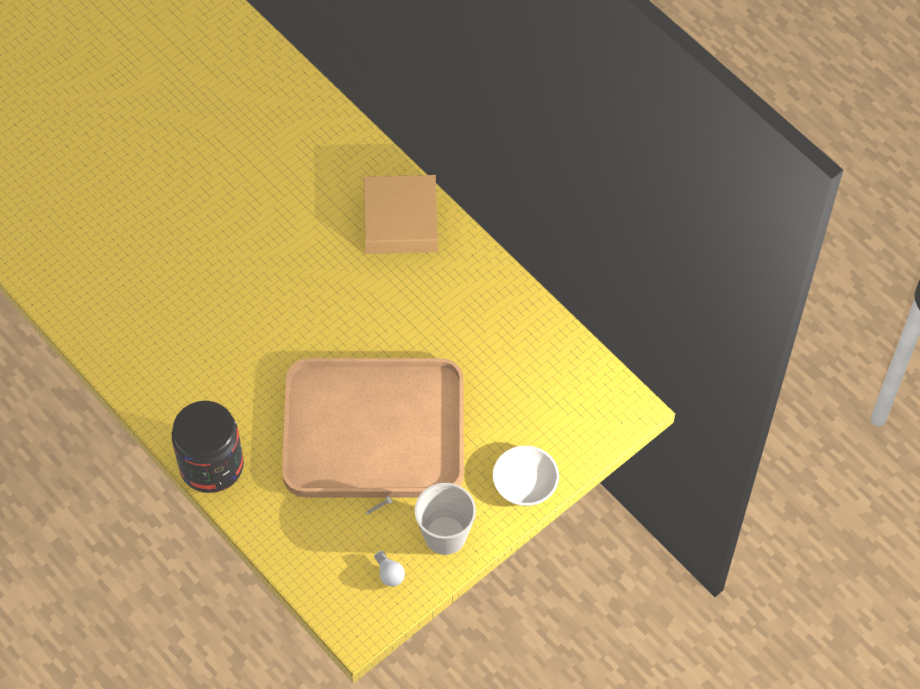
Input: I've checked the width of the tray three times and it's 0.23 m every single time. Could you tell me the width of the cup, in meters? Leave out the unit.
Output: 0.07
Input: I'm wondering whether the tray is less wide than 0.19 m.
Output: Nope
